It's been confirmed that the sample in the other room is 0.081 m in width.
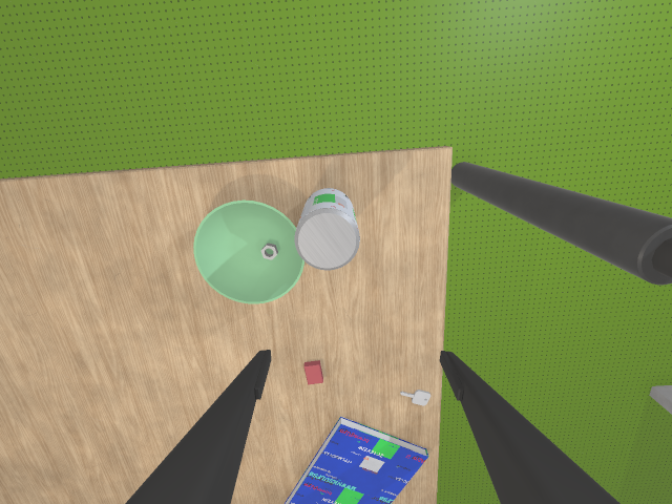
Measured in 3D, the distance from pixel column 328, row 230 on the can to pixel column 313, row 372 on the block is 0.283 m.
